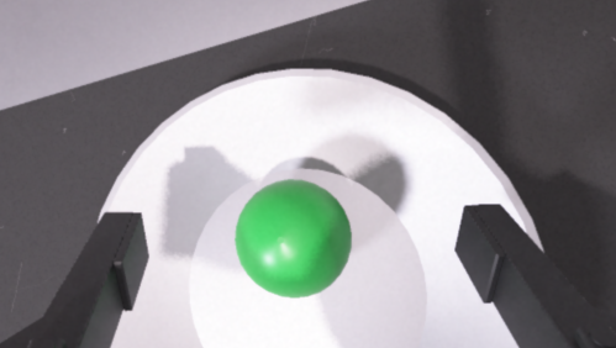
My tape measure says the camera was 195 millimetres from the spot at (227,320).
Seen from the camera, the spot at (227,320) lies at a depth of 195 millimetres.
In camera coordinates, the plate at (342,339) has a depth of 187 millimetres.
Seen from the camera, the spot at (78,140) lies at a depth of 218 millimetres.
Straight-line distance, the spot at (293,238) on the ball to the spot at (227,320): 66 millimetres.
